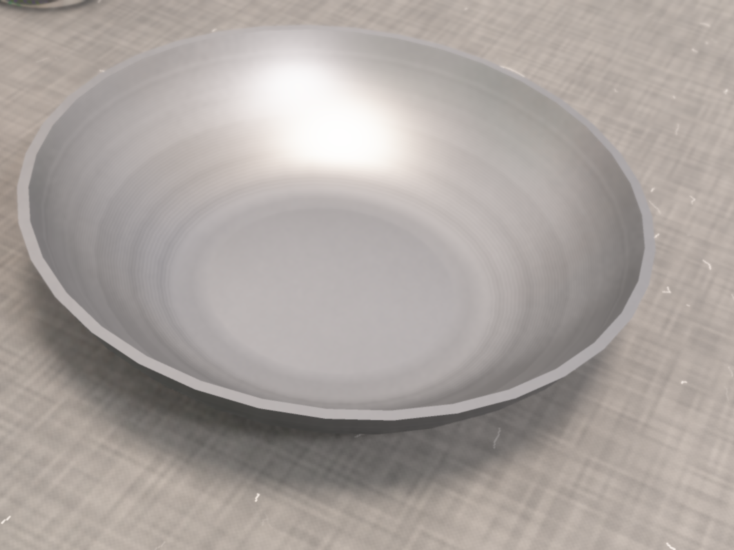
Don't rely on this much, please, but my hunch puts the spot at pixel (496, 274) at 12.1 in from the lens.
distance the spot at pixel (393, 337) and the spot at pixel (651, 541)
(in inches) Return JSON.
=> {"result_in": 3.7}
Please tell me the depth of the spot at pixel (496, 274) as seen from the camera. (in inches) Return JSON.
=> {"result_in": 15}
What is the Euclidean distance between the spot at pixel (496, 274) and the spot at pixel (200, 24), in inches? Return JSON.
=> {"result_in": 7.1}
